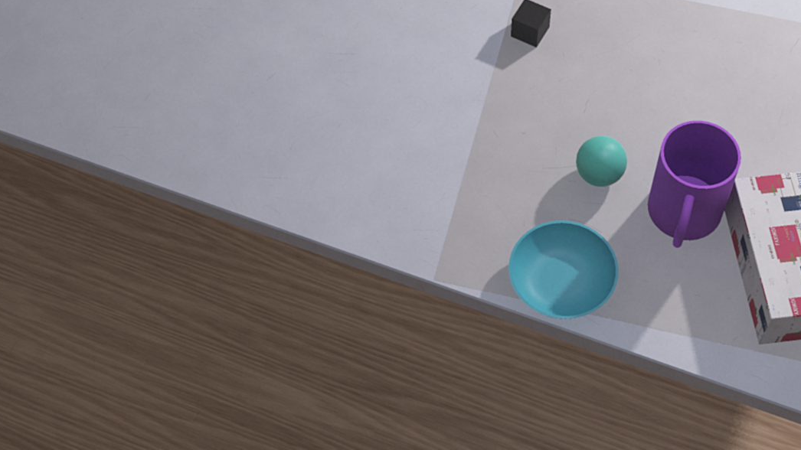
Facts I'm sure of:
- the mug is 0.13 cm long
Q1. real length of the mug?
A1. I think there's been a mix-up: it looks like 0.13 meters, not 0.13 cm.

